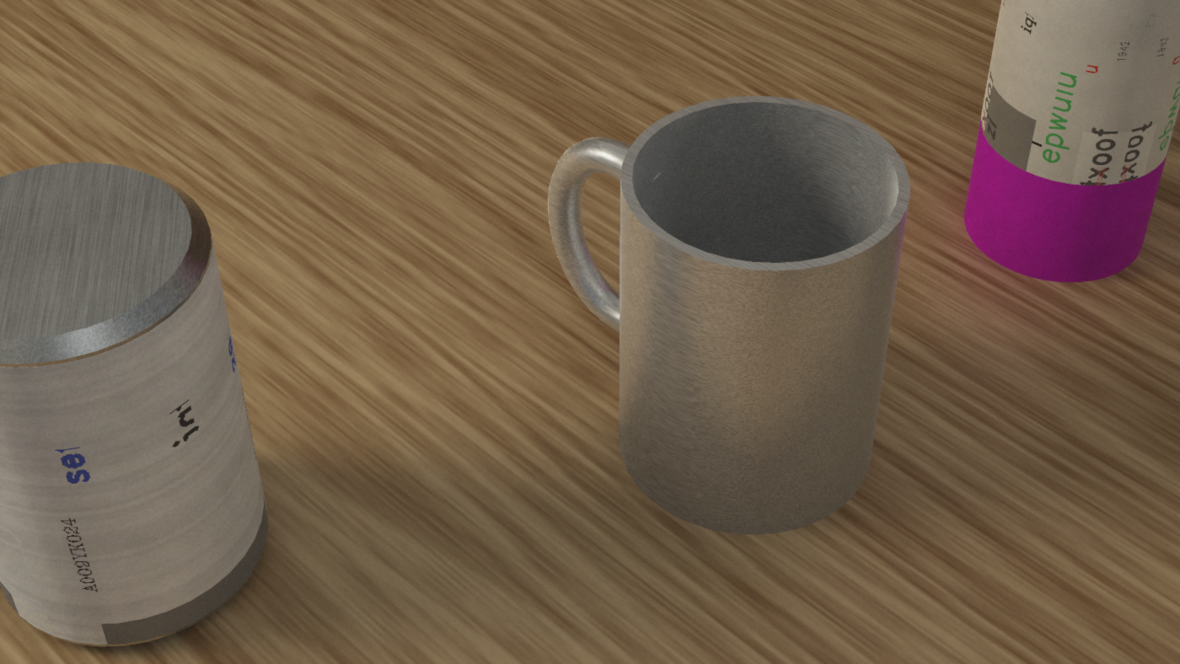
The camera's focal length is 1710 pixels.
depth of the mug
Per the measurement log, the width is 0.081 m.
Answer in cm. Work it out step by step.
Actual span: about 8.1 cm, as given
Edge pixels: (620, 356), (899, 268)
Span in pixels = sqrt((899 - 620)^2 + (356 - 268)^2) = 293 px
Depth = focal length * actual span / span in pixels = 1710 * 8.1 / 293 = 47.3 cm
